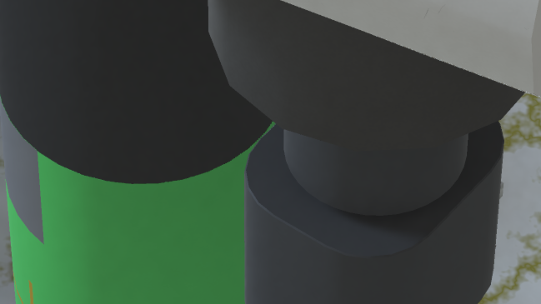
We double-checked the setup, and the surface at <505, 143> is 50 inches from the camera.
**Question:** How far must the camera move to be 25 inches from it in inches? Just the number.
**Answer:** 25

